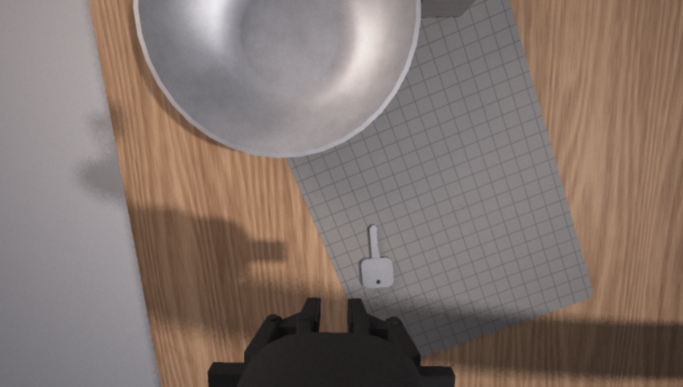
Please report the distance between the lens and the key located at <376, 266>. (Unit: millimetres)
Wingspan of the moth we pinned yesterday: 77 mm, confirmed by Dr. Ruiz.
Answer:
263 mm from the camera.
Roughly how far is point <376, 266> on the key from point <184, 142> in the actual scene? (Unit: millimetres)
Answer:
Just about 193 mm.
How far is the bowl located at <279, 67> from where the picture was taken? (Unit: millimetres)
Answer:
I'd estimate 235 mm.
